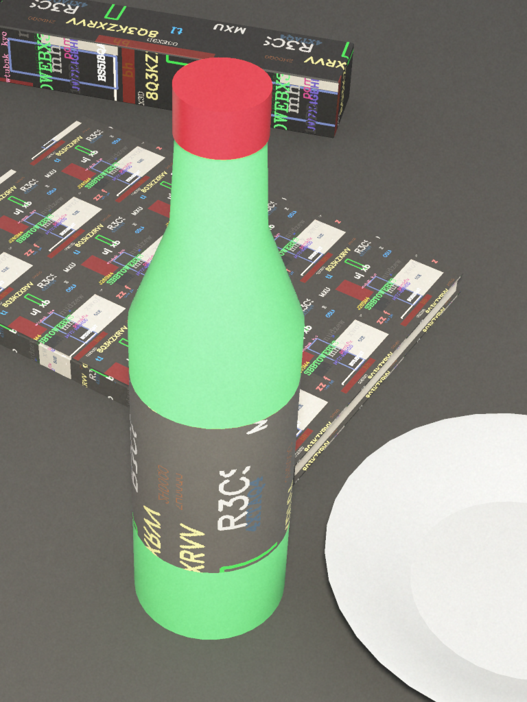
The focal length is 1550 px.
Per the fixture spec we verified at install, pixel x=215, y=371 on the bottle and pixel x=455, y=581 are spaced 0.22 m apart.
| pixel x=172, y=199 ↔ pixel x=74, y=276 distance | 0.331 m. |
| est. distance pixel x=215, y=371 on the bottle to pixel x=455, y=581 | 0.22 m. |
